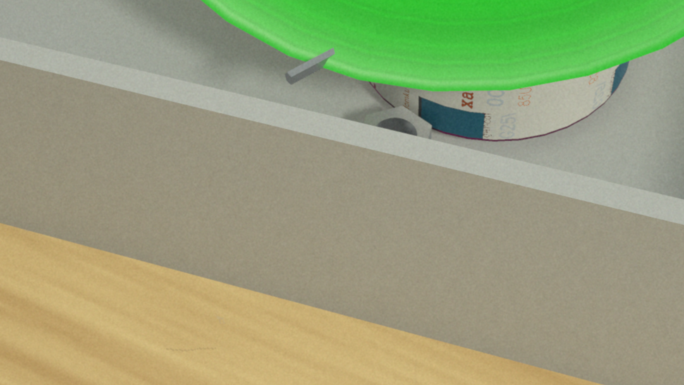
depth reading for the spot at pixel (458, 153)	0.3 meters.
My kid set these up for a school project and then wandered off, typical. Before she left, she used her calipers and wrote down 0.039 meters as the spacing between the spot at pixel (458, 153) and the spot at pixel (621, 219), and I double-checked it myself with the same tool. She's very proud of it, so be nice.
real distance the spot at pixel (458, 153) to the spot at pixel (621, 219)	0.039 meters.
